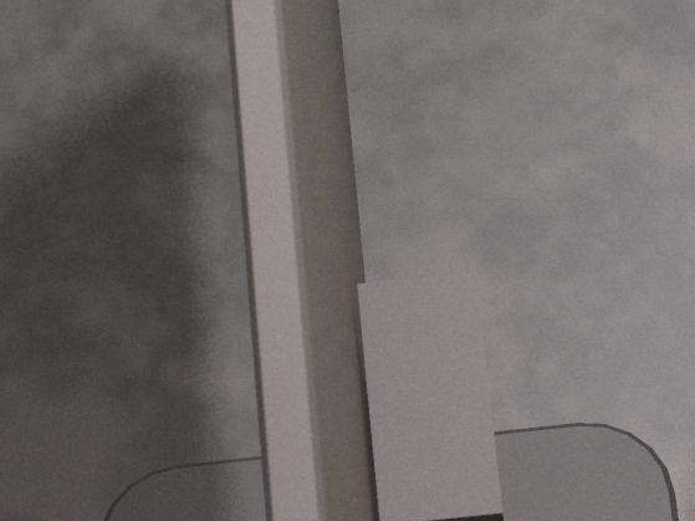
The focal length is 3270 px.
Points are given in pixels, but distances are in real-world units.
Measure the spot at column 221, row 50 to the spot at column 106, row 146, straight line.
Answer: The distance is about 0.049 metres.
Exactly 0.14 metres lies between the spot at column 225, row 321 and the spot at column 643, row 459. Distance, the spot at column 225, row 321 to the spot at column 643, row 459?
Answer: 0.14 metres
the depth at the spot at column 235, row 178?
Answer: It's 1.049 metres away.
